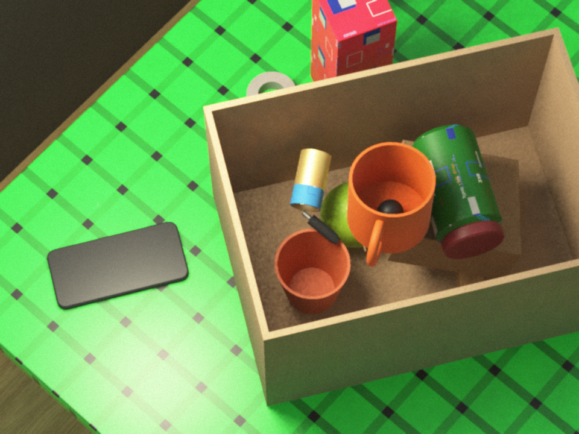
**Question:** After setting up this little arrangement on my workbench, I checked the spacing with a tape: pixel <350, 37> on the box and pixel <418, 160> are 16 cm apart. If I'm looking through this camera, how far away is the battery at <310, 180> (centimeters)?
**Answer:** 182

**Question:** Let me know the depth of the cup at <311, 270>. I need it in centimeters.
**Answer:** 192

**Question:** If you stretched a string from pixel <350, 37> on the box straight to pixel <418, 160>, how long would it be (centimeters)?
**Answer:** 16

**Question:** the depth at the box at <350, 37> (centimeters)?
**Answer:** 181

